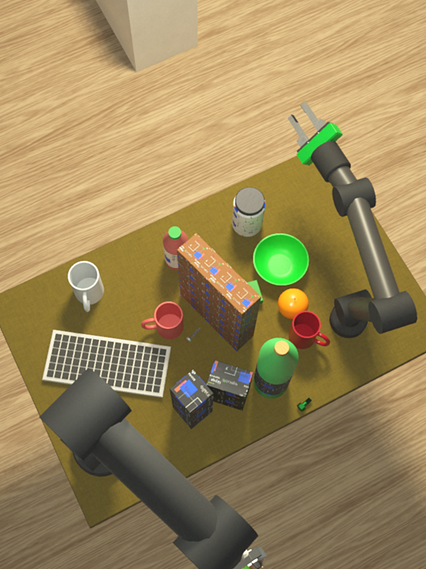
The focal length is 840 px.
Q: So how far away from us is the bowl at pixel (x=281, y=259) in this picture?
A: Approximately 2.18 m.
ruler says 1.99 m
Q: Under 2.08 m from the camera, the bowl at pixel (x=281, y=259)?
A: Yes
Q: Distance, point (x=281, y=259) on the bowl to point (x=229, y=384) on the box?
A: Straight line: 0.38 m.
